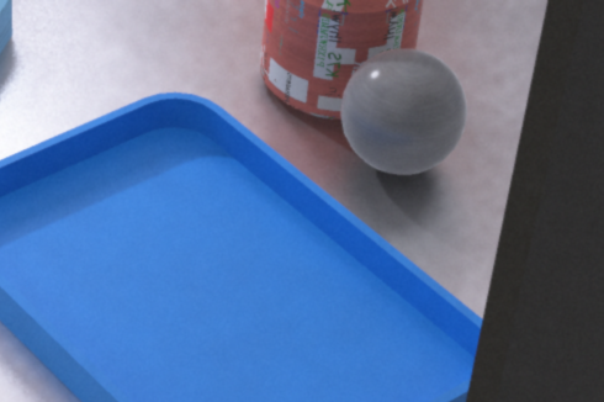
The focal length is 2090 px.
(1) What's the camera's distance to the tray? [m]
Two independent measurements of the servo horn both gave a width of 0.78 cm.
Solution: Around 1.03 m.
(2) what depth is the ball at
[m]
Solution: 1.074 m or so.
